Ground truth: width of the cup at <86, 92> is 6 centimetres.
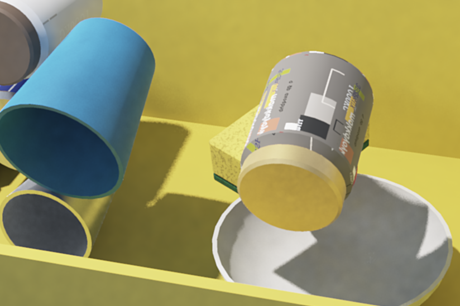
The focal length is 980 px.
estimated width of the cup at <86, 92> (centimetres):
6
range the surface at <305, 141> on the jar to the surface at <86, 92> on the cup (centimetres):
12.4
